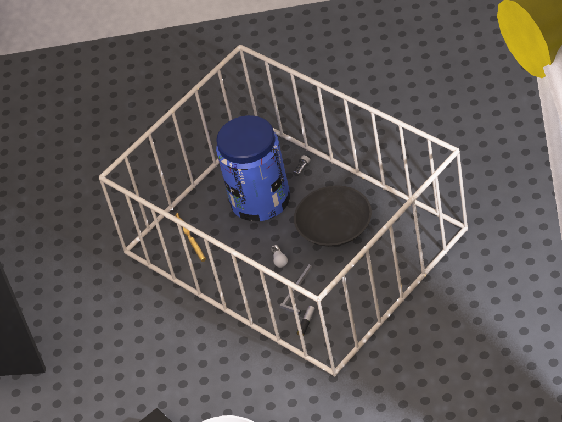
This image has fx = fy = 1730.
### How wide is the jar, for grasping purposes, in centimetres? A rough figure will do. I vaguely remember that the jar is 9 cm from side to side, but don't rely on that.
8

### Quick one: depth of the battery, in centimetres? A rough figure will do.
229

